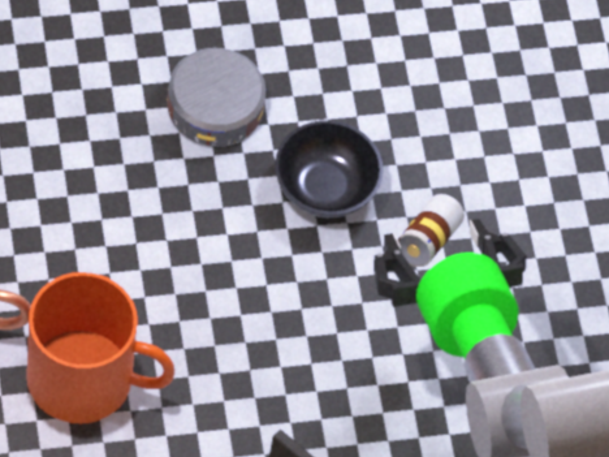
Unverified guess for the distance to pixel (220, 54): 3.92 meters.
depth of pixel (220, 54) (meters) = 3.05
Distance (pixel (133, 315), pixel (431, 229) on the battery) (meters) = 0.25
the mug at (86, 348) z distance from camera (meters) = 2.93
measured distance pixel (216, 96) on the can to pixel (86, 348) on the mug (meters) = 0.26
